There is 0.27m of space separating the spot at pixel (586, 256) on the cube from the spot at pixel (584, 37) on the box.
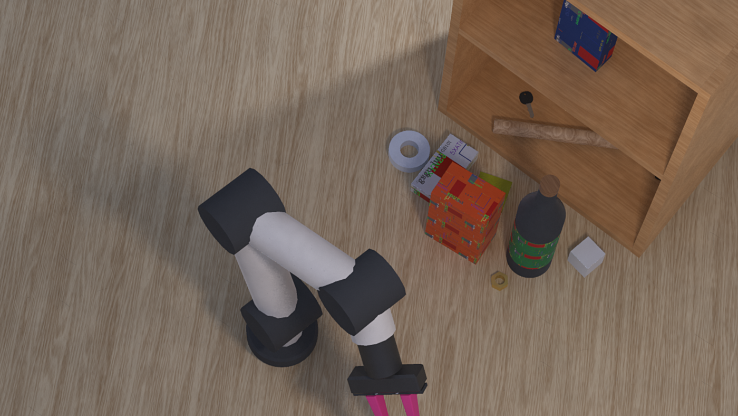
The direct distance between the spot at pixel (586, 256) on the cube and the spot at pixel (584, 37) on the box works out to 0.27m.
